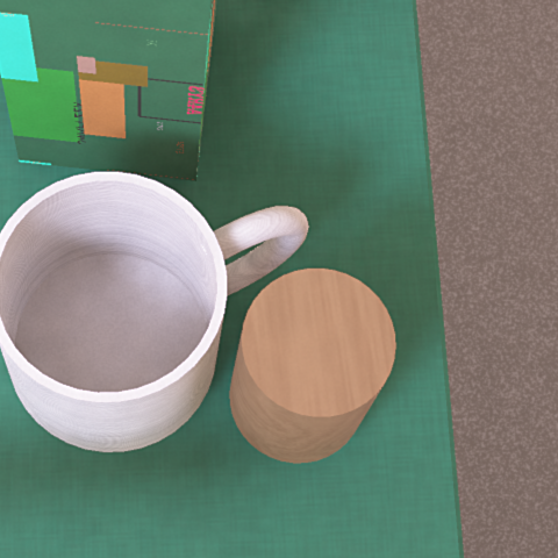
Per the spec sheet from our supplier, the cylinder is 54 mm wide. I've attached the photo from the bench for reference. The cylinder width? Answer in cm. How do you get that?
Actual size ≈ 5.4 cm (given)
So the width is 5.4 cm.
